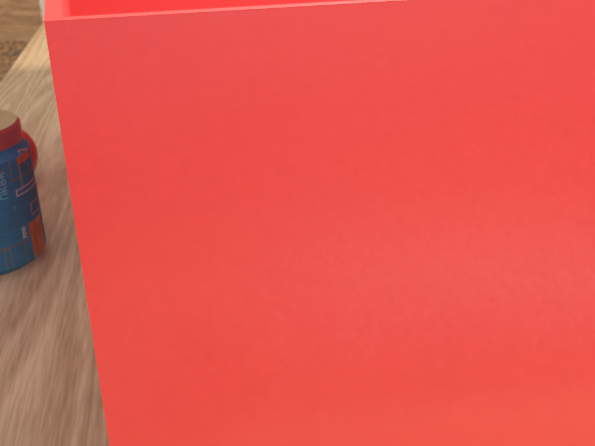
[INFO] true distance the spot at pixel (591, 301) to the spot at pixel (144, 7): 61 centimetres
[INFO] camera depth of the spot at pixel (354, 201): 25 centimetres
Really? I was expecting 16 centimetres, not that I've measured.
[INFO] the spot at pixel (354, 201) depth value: 25 centimetres
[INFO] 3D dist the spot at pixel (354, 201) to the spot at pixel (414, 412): 10 centimetres
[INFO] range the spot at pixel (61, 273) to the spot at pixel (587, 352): 35 centimetres
